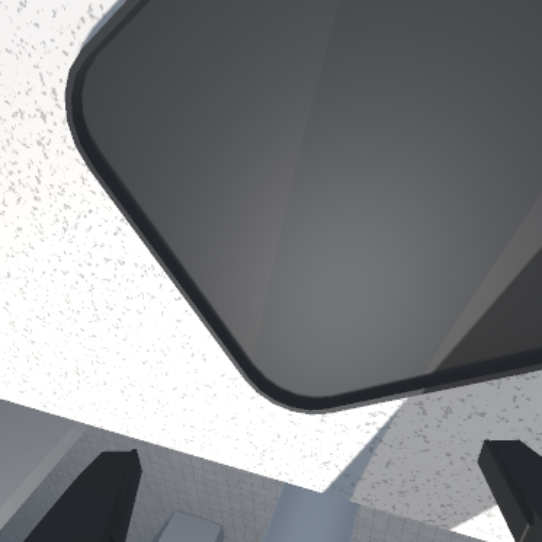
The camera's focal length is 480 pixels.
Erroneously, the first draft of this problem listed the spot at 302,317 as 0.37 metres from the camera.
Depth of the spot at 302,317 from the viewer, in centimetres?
It's 30.8 centimeters away.

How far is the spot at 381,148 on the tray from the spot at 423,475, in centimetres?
It comes to 24.3 centimeters.

